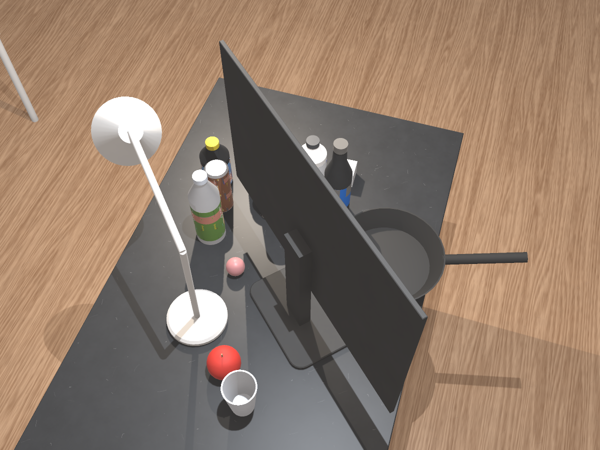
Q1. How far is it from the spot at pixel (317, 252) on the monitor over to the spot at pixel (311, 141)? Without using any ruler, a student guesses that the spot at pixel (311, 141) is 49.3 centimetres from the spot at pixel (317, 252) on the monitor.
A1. Roughly 41.4 centimetres.

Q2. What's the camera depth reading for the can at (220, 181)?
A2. Its depth is about 141.3 centimetres.

